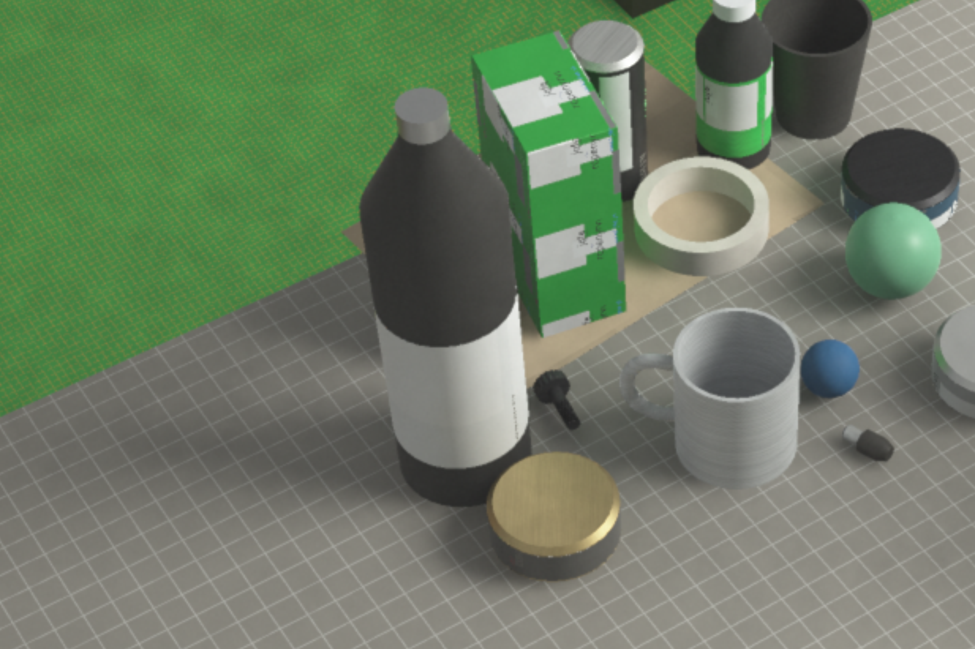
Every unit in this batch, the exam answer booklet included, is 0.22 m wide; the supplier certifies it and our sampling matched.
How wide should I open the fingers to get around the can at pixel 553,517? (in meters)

0.08

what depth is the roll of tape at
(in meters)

1.74

